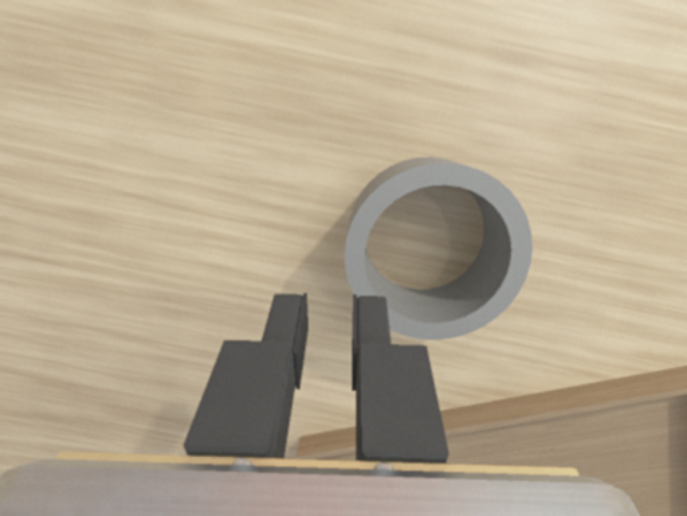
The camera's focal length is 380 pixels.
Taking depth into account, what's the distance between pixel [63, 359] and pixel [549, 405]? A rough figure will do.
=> 36 centimetres
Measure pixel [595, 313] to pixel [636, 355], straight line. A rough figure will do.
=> 5 centimetres
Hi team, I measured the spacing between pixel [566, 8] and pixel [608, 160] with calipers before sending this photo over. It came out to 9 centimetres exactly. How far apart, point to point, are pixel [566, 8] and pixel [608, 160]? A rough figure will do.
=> 9 centimetres
